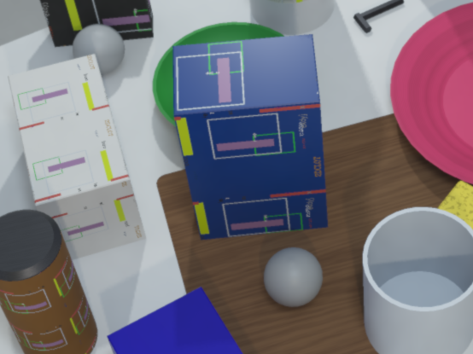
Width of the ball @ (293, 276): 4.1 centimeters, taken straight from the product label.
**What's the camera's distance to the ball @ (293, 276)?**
84.5 centimeters

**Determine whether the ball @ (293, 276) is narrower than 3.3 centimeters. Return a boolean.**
false

